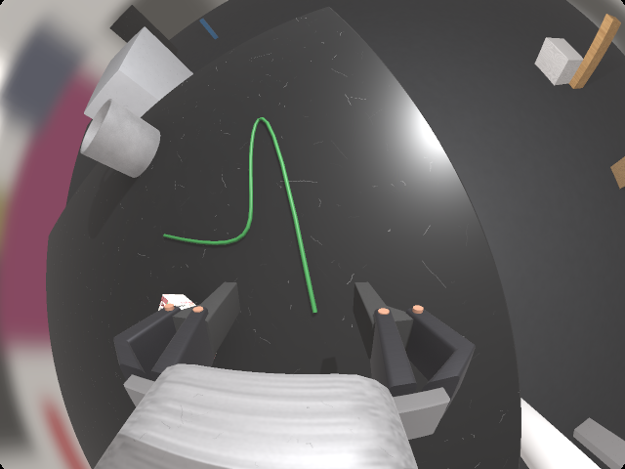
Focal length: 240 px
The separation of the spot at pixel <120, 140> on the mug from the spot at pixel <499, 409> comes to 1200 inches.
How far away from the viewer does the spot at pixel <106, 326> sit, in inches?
It's 11 inches away.

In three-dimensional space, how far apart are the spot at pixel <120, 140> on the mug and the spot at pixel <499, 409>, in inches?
Roughly 20.6 inches. The 1200 inches figure must have the wrong number or unit.

